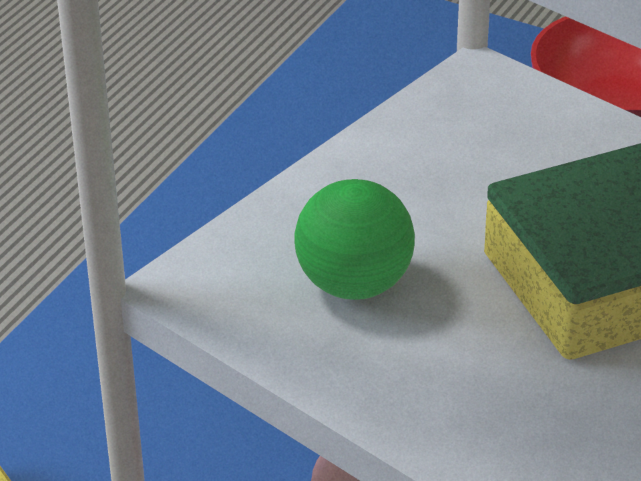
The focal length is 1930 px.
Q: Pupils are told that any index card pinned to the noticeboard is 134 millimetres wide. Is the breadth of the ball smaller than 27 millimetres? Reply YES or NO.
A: NO
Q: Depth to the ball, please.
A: 666 millimetres
